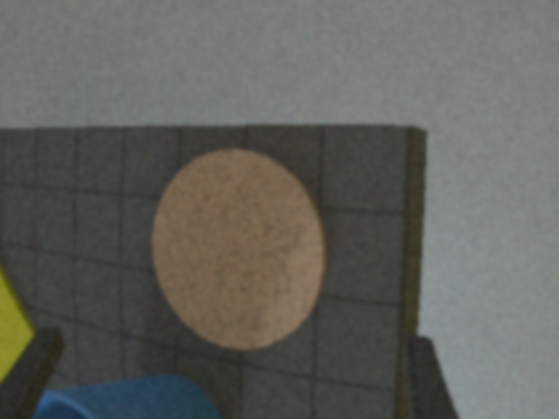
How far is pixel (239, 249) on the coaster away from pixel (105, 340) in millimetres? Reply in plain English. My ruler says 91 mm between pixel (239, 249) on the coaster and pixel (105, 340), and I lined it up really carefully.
Measured in 3D, the distance from pixel (239, 249) on the coaster to pixel (105, 340) is 91 mm.
